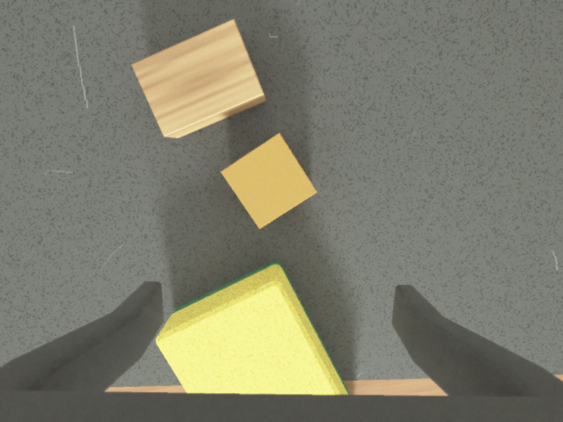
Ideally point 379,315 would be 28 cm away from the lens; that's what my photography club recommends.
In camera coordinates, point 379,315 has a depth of 20.4 cm.
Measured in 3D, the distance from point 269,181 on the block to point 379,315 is 10.7 cm.
